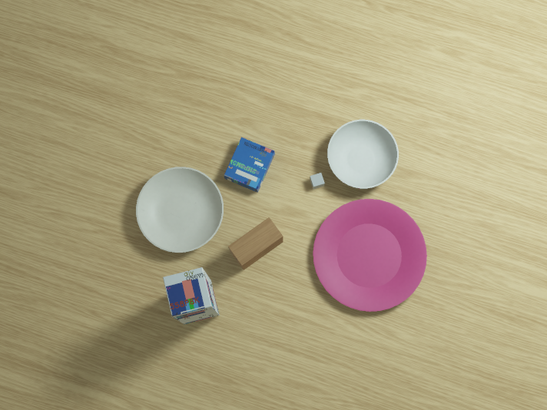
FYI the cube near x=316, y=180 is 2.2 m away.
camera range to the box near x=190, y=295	1.9 m
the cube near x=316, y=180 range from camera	2.2 m
